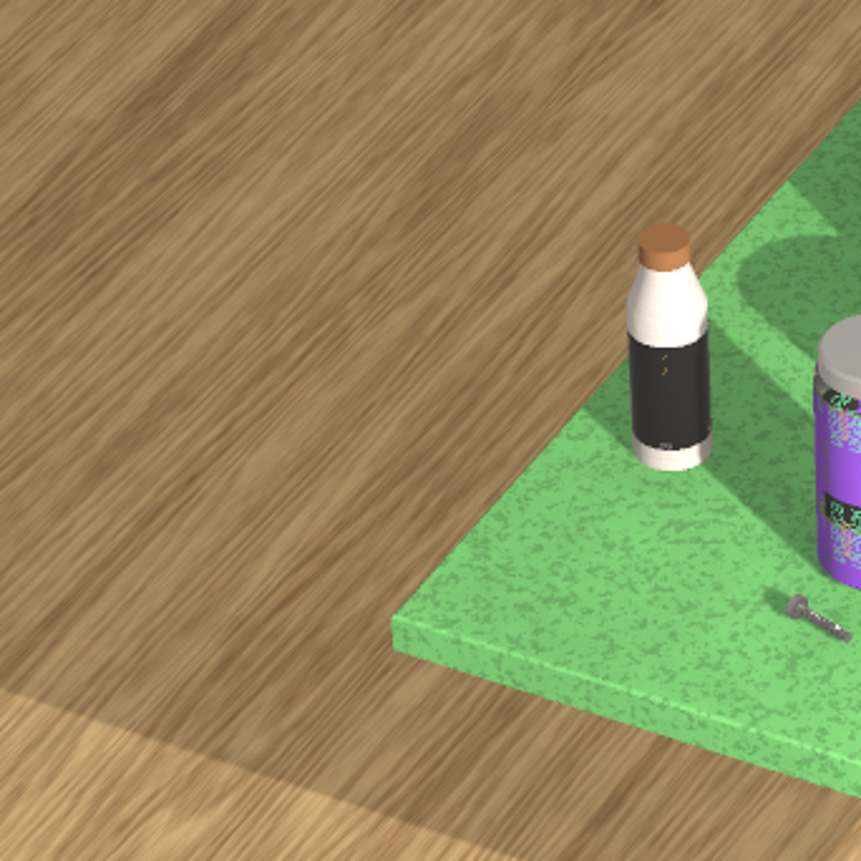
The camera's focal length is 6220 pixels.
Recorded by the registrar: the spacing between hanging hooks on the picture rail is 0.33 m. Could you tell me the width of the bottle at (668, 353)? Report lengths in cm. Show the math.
Distance: about 358.0 cm
Edges: (628, 348), (708, 345)
Size in the image = sqrt((708 - 628)^2 + (348 - 345)^2) = 80 px
Physical size = distance * size in the image / focal length = 358.0 * 80 / 6220 = 4.6 cm
